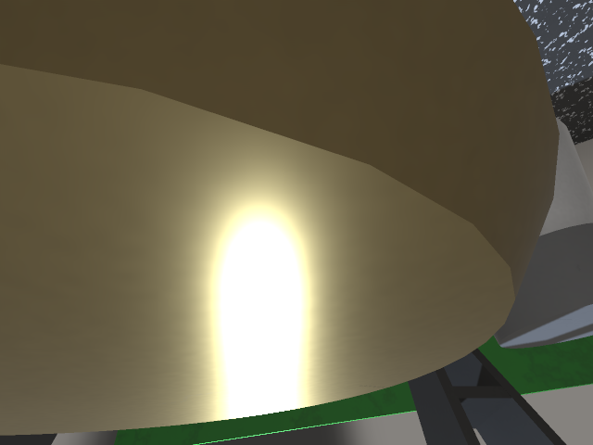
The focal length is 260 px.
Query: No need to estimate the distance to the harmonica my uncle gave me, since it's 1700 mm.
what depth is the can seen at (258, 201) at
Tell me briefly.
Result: About 5 mm from the camera.
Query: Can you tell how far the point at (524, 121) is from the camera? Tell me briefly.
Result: The point at (524, 121) sits about 8 mm away.
